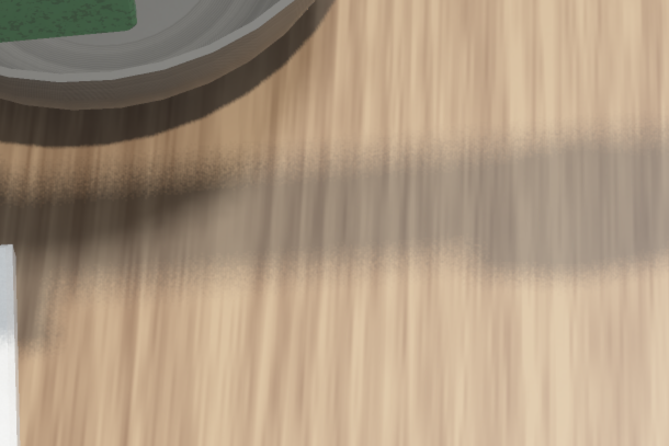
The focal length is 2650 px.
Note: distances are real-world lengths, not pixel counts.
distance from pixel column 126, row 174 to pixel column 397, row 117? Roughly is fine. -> 0.09 m.
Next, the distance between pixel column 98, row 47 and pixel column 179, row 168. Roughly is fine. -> 0.05 m.
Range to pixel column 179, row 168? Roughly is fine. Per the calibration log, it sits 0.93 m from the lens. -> 0.93 m.
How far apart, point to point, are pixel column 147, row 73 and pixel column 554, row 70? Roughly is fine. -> 0.16 m.
